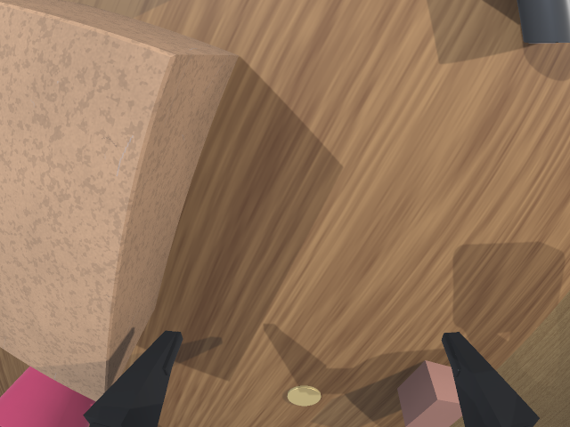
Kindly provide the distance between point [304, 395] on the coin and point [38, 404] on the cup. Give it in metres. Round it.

0.18 m

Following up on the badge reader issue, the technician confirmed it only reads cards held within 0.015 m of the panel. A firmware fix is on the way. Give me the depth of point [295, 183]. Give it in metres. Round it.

0.15 m

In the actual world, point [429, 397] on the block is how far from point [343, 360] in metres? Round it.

0.06 m

